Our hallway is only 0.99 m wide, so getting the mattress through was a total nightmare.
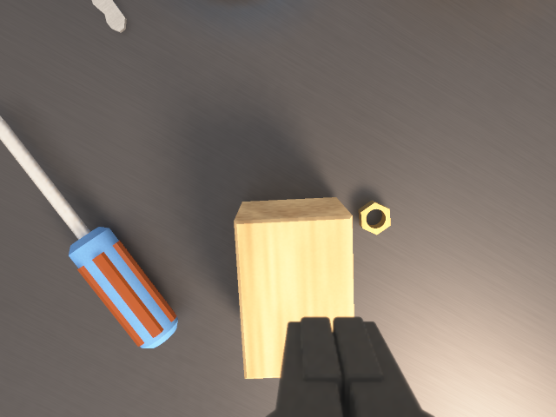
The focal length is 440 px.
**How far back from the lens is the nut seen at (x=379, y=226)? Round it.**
about 0.2 m

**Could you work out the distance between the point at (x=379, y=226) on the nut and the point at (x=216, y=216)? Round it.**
about 0.07 m

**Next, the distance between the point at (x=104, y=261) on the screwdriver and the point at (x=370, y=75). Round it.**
about 0.14 m

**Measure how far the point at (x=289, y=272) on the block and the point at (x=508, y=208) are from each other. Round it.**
about 0.11 m

